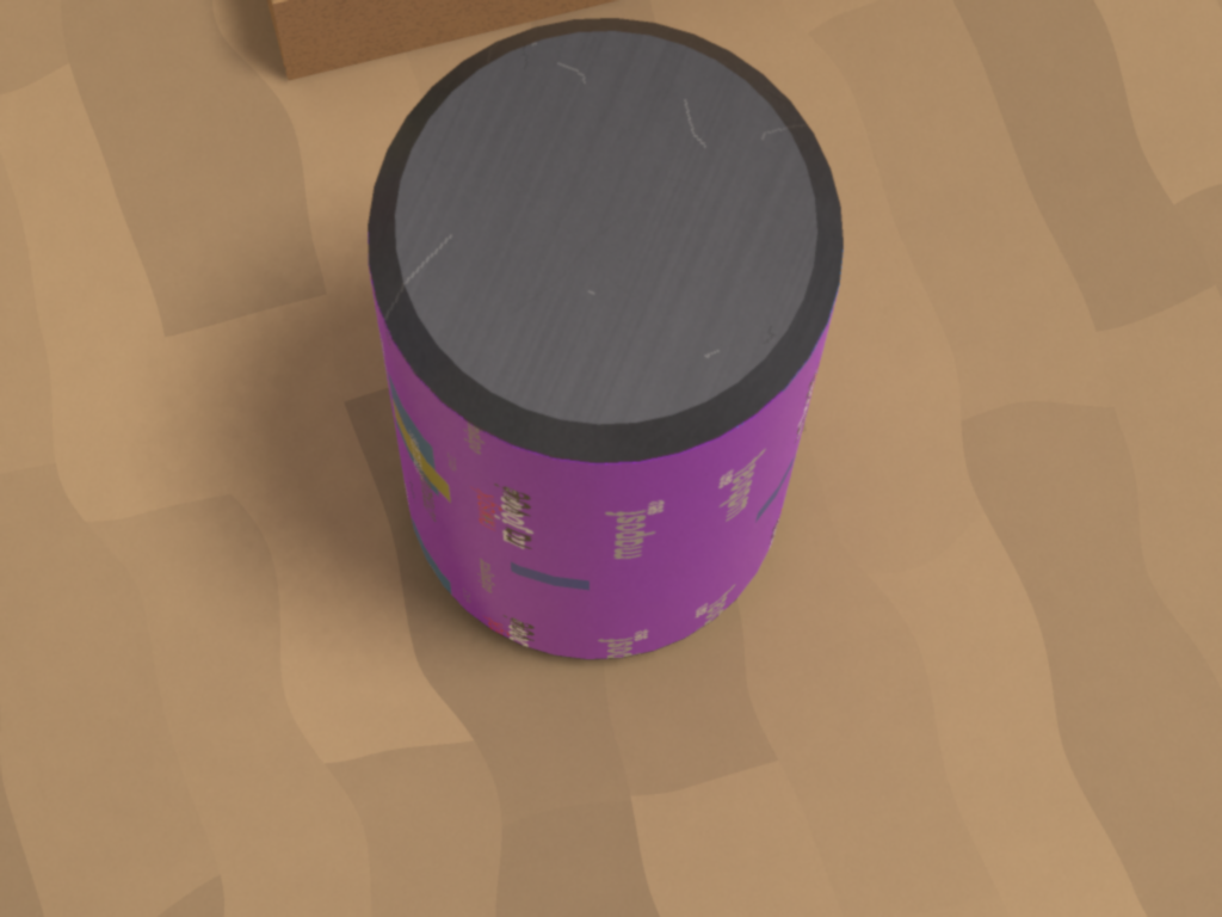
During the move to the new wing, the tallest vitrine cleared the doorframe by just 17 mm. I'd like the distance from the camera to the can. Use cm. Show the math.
True size ~ 6.5 cm
Edges: (387, 373), (836, 298)
Size in pixels = sqrt((836 - 387)**2 + (373 - 298)**2) = 455 px
Focal length ~ 2960 px
Depth = focal length * true size / size in pixels = 2960 * 6.5 / 455 = 42.3 cm
